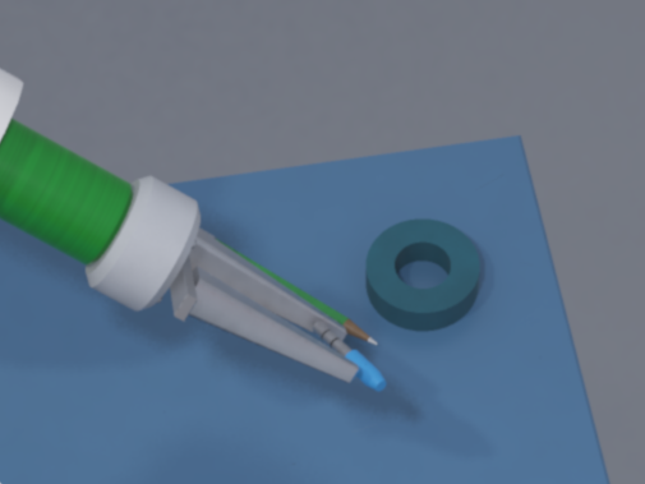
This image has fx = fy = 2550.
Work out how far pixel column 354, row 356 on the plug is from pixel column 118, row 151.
1.38 m.
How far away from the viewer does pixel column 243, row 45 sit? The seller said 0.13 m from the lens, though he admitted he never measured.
2.72 m.
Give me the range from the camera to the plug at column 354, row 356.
1.28 m.
